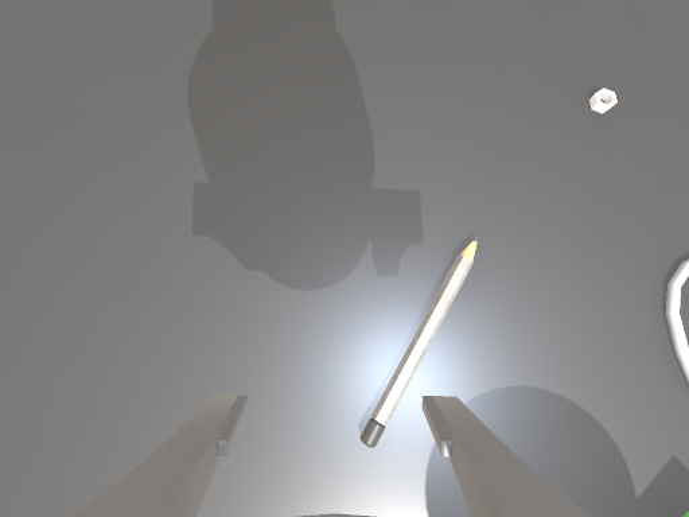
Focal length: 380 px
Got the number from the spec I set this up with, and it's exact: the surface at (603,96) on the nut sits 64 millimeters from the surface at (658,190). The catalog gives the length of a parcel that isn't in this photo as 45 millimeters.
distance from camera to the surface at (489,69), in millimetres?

234

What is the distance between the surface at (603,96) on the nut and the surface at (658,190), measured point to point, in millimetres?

64

